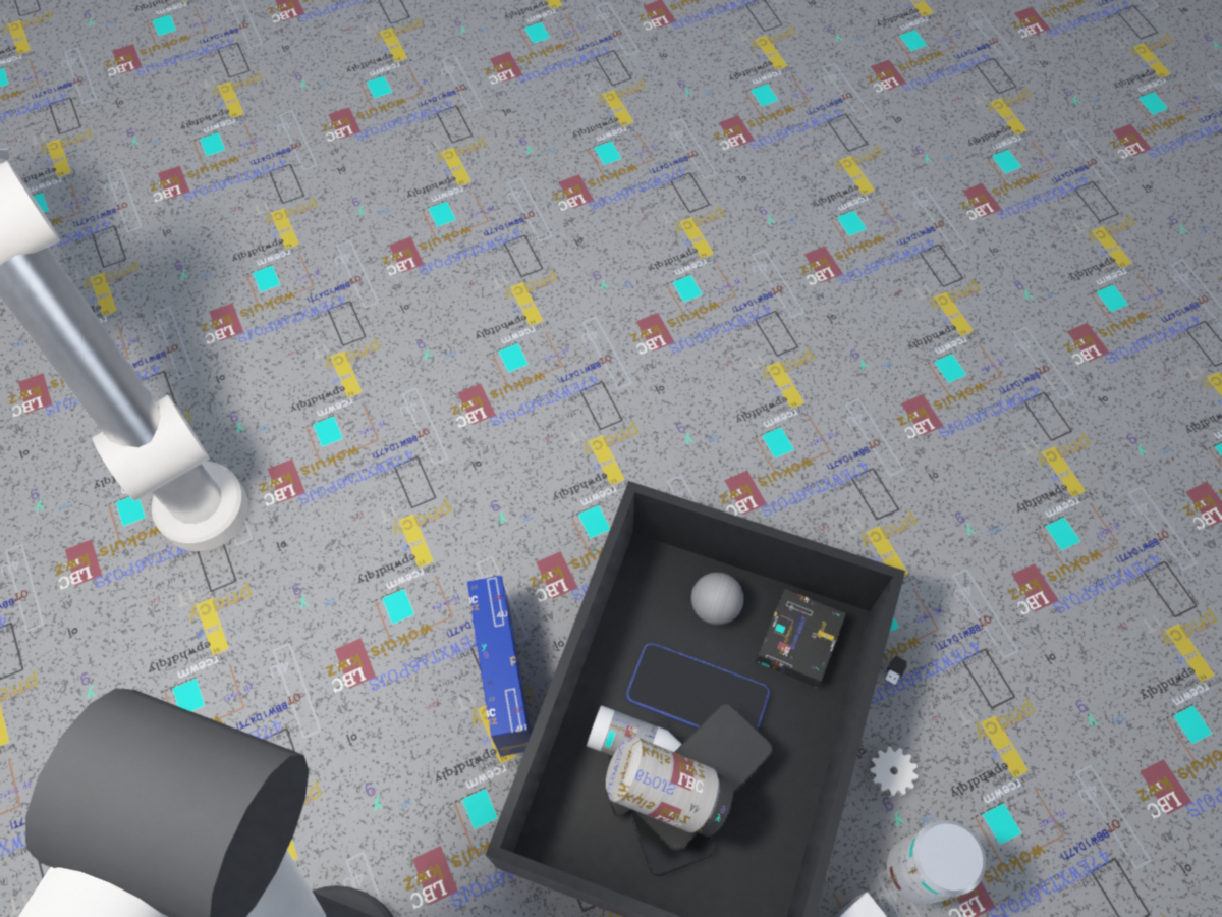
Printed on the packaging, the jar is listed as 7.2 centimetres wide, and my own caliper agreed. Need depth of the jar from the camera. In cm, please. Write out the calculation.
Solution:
True size: about 7.2 cm (as stated)
Opposite edges: (657, 818), (682, 756)
Size in pixels = sqrt((682 - 657)^2 + (818 - 756)^2) = 67 px
Focal length: about 1140 px
Distance = focal length * true size / size in pixels = 1140 * 7.2 / 67 = 122.5 cm
